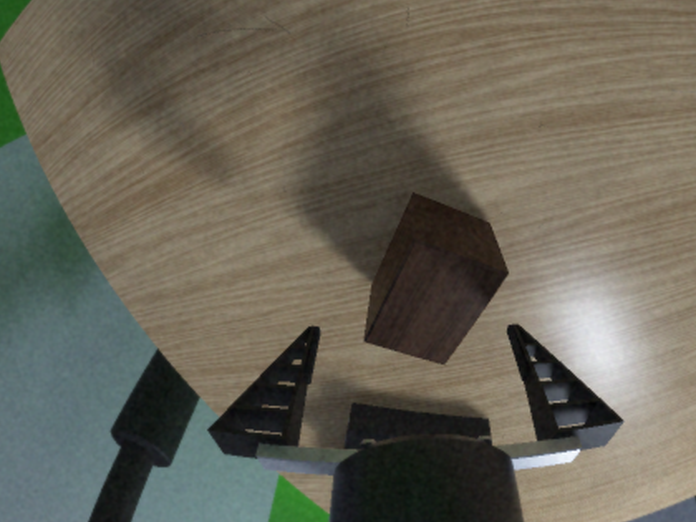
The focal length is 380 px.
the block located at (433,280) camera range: 5.9 inches
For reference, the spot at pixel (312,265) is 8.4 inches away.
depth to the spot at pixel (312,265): 8.4 inches
